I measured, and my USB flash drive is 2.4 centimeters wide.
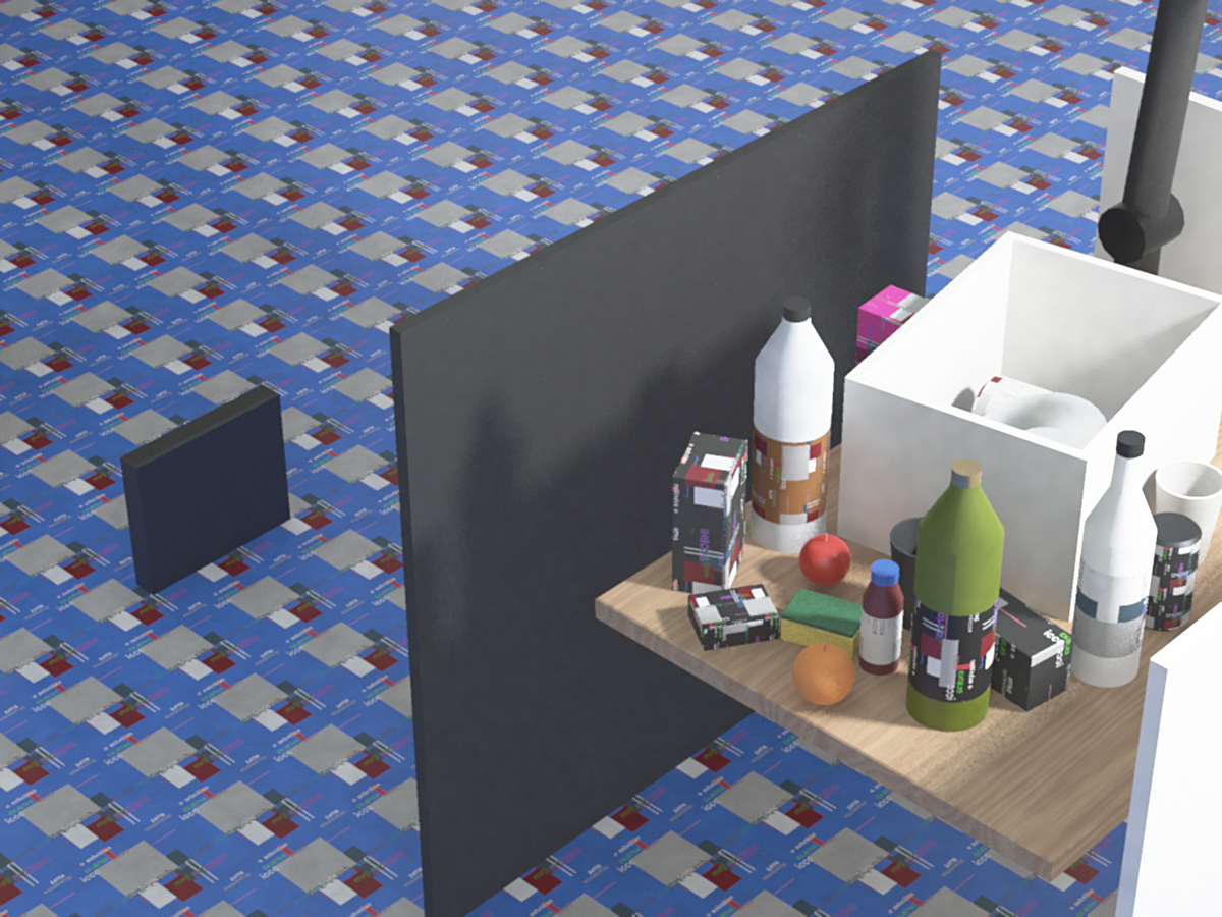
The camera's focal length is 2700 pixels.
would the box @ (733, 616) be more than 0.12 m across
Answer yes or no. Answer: no
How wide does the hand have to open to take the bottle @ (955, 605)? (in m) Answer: The span of the bottle @ (955, 605) from edge to edge is 0.09 m.
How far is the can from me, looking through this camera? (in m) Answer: In camera coordinates, the can has a depth of 2.96 m.
